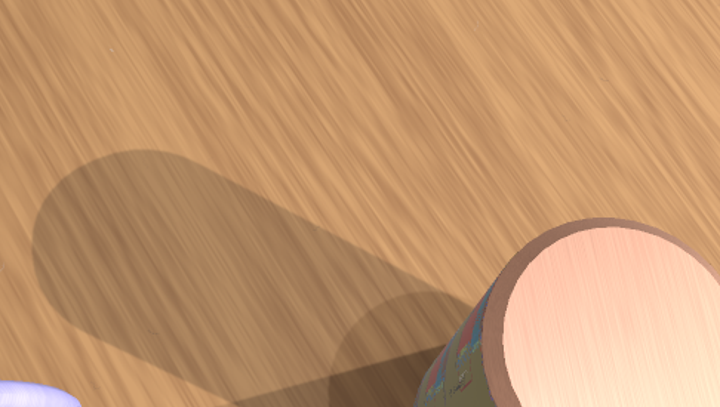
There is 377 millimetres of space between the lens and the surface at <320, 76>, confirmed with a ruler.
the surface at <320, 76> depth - 377 millimetres
